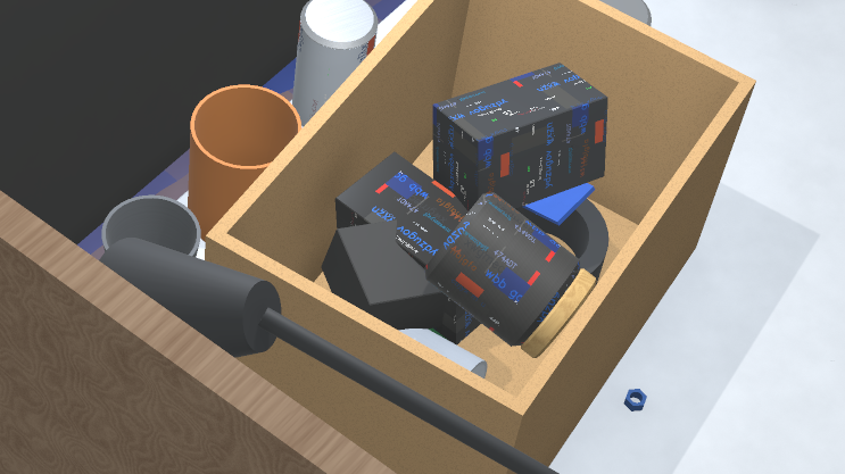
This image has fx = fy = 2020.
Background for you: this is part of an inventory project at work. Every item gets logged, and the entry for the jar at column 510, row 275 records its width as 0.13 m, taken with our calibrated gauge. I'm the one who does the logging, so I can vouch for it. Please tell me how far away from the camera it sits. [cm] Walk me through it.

True span ≈ 13.0 cm (given)
Opposite edges: (453, 230), (568, 321)
Span in pixels = √((568 - 453)² + (321 - 230)²) = 147 px
Depth = focal length · true span / span in pixels = 2020 · 13.0 / 147 = 178.6 cm
